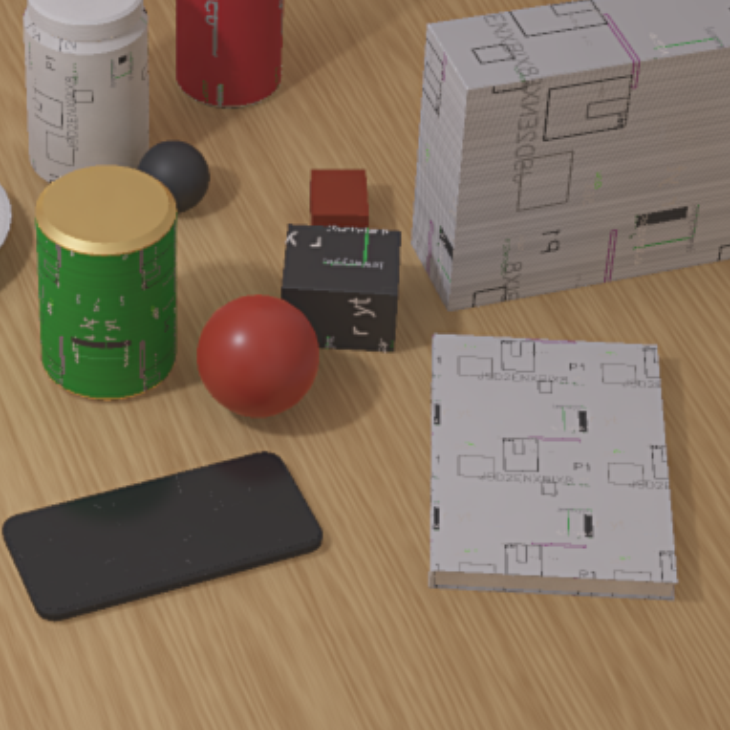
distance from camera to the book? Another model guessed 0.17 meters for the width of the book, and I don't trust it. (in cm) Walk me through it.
Physical span: about 12.4 cm
Endpoints: (430, 464), (665, 469)
Apparent span = sqrt((665 - 430)^2 + (469 - 464)^2) = 235 px
Focal length: about 2730 px
Depth = focal length * physical span / apparent span = 2730 * 12.4 / 235 = 144.1 cm
